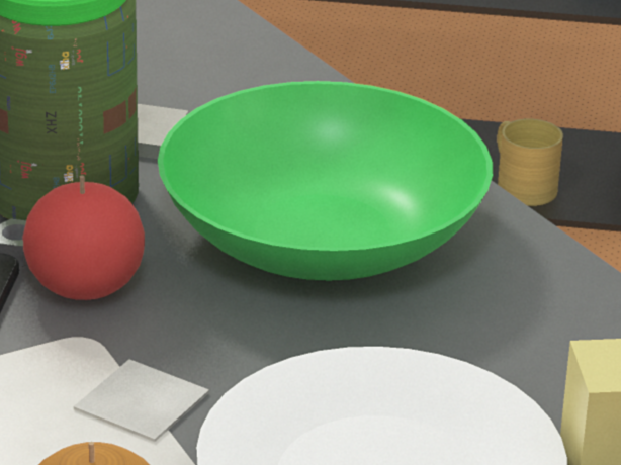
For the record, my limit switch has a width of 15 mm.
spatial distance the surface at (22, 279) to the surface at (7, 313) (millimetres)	34
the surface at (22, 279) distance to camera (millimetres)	1282
